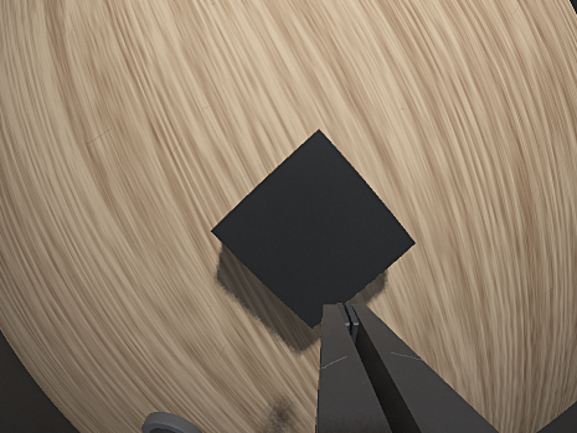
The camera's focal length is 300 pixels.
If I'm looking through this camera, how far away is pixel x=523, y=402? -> 31.5 centimeters
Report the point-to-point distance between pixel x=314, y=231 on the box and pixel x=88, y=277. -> 25.8 centimeters
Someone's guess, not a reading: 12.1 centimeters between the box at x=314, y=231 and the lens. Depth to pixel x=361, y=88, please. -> 23.2 centimeters
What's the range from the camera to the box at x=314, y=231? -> 20 centimeters
